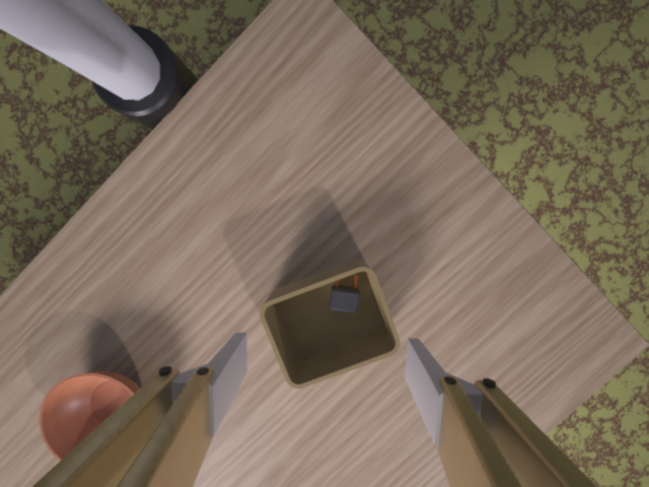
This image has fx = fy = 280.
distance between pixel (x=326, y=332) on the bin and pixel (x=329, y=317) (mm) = 19
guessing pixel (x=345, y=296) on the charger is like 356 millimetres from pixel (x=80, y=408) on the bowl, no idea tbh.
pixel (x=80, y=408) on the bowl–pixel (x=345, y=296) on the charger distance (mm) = 341
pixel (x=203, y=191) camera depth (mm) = 319
